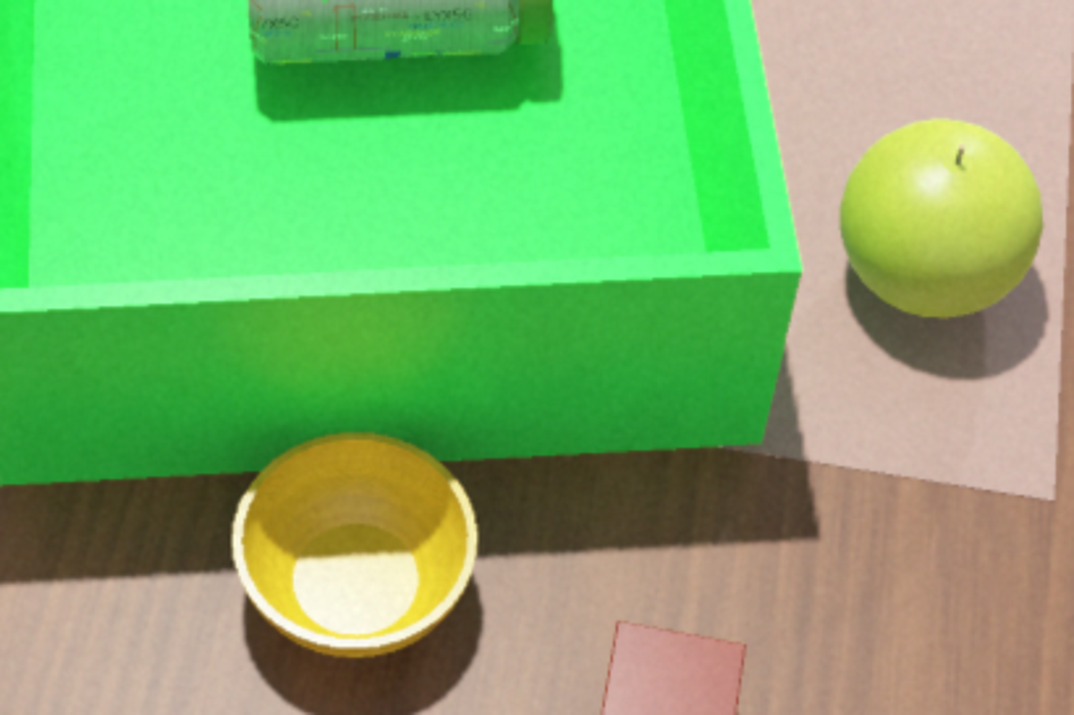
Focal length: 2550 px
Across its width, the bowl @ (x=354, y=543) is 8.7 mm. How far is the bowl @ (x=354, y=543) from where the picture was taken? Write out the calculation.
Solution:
8.7 mm can't be right, so I'll go by the picture.
True size ≈ 8.7 cm
Edge pixels: (273, 624), (436, 461)
Size in the image = √((436 - 273)² + (624 - 461)²) = 231 px
Distance = focal length · true size / size in the image = 2550 · 8.7 / 231 = 96.0 cm
